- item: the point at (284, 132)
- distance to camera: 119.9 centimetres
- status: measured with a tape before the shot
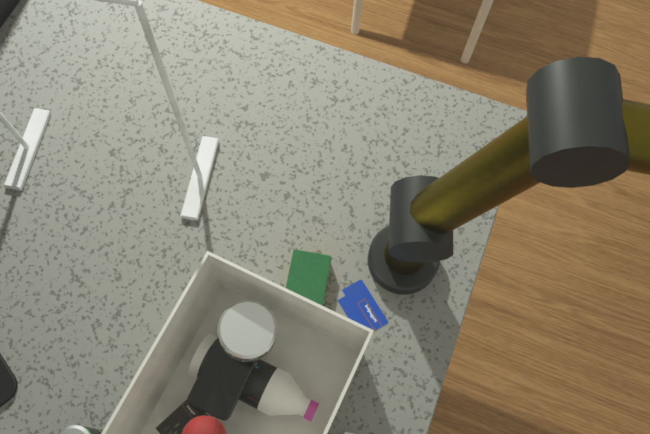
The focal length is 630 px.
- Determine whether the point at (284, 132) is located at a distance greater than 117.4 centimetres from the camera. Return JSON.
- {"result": true}
